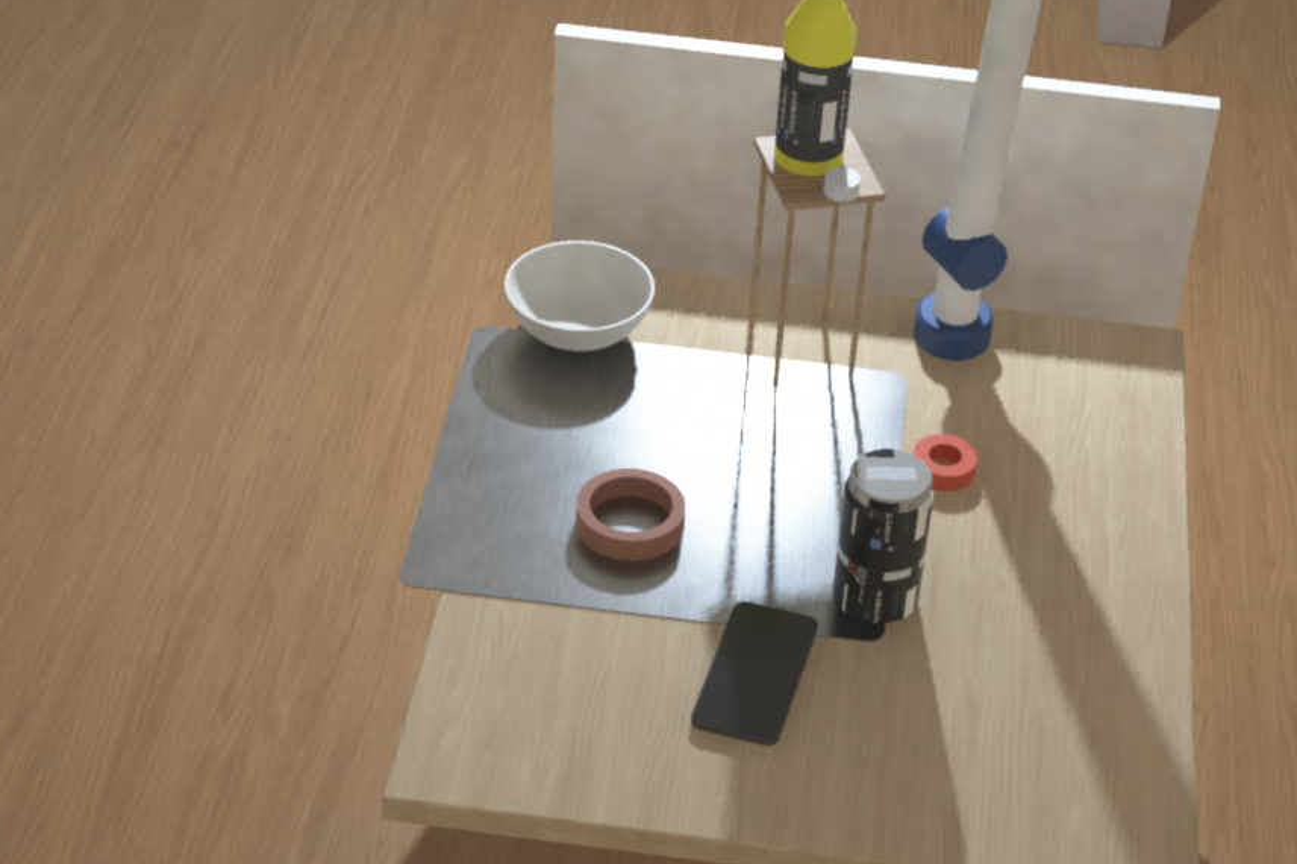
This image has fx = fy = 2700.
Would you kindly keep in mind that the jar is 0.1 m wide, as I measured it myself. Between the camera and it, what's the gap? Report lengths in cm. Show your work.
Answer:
Actual size = 10.0 cm (as stated)
Edges: (840, 530), (926, 541)
Size in pixels = √((926 − 840)² + (541 − 530)²) = 87 px
Depth = focal length × actual size ÷ size in pixels = 2700 × 10.0 ÷ 87 = 310.3 cm
